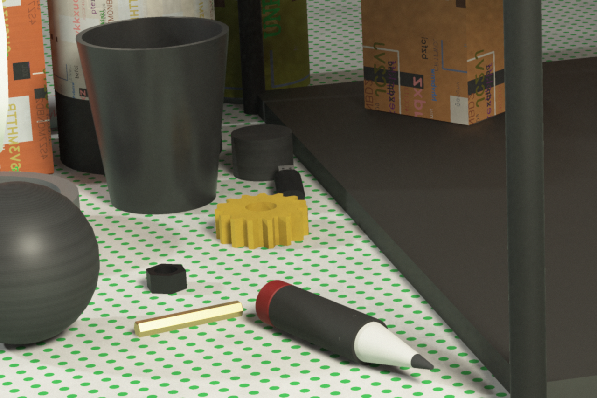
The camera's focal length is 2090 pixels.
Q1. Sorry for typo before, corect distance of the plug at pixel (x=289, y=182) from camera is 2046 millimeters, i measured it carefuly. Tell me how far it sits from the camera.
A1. 2046 millimeters.

